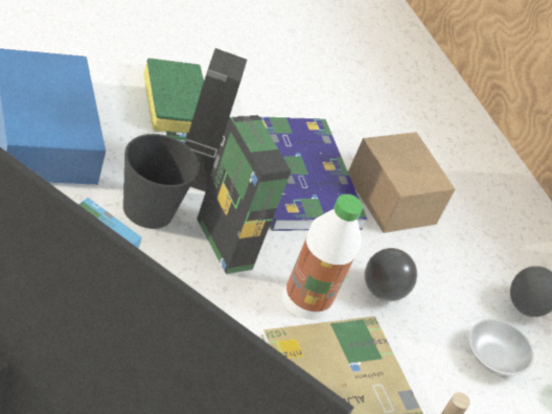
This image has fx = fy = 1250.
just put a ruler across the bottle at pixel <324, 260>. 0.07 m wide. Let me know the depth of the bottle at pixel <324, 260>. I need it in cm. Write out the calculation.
True span = 7.0 cm (given)
Endpoints: (304, 246), (349, 267)
Span in pixels = √((349 − 304)² + (267 − 246)²) = 50 px
Depth = focal length × true span / span in pixels = 1250 × 7.0 / 50 = 175.0 cm
